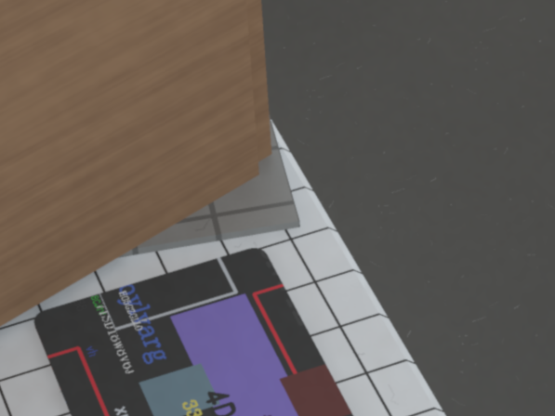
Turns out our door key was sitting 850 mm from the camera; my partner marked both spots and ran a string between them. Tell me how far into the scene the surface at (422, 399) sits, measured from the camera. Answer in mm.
441 mm
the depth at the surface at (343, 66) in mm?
1963 mm
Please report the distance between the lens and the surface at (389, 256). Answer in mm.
1783 mm
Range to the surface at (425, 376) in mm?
1685 mm
